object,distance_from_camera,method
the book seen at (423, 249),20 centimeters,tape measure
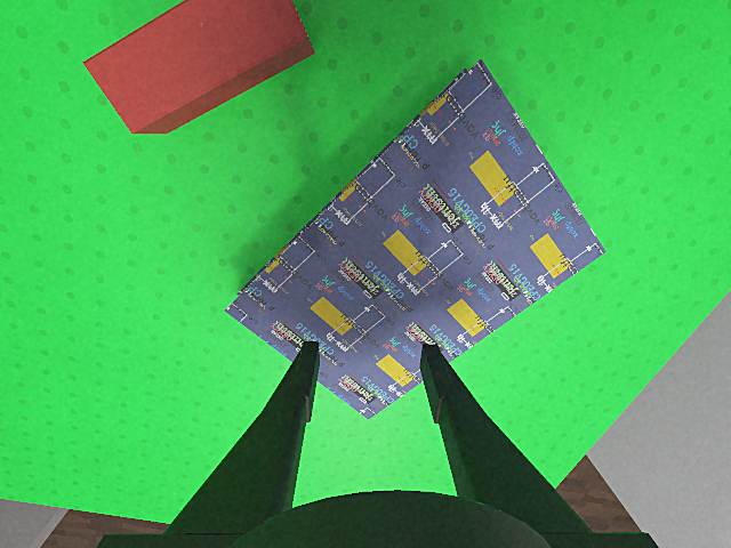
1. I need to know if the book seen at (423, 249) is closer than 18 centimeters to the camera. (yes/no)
no
